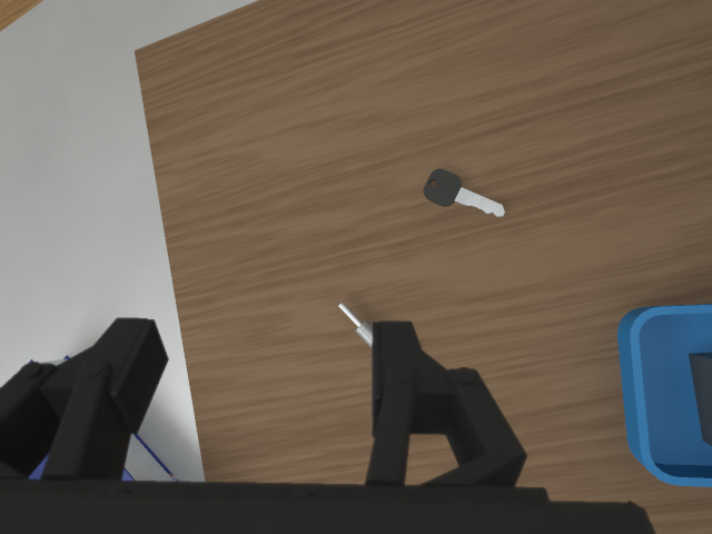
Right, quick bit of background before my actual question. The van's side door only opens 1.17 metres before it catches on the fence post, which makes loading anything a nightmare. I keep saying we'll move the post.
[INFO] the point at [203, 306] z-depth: 0.3 metres
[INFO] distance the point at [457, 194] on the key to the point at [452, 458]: 0.15 metres
